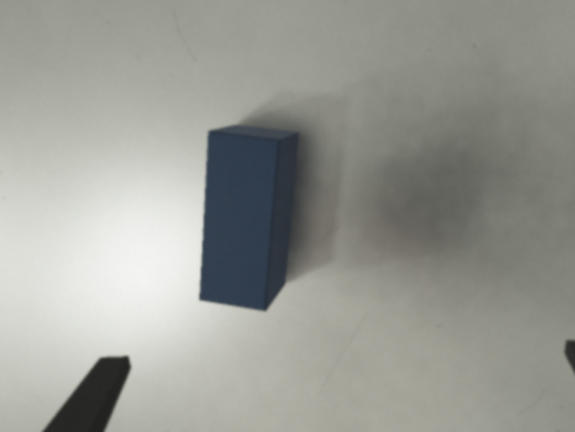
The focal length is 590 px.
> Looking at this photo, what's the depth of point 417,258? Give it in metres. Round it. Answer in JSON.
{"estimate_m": 0.2}
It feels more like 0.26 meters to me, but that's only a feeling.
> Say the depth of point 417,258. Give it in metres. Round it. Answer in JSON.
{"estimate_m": 0.2}
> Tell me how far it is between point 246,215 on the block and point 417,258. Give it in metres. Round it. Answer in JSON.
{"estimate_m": 0.06}
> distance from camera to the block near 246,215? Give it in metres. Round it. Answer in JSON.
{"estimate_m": 0.18}
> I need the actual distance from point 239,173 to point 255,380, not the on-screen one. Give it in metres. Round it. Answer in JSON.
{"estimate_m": 0.09}
